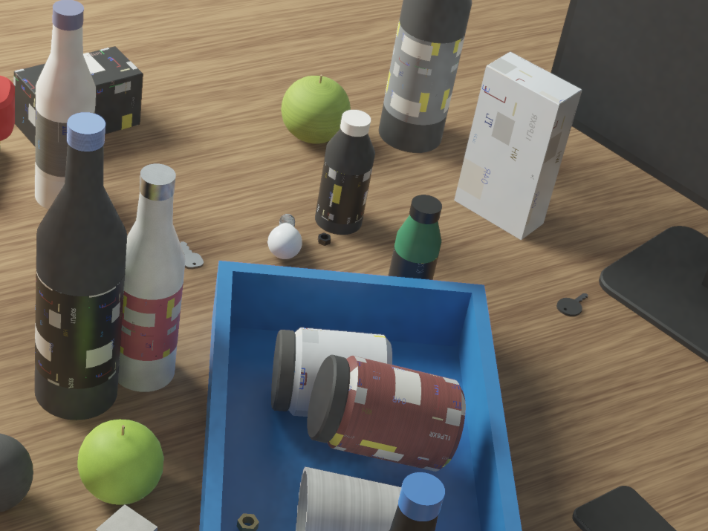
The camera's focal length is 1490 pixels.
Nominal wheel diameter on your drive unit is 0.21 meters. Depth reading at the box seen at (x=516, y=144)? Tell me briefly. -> Around 1.59 meters.
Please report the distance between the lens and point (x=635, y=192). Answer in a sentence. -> I'd say 1.75 meters.
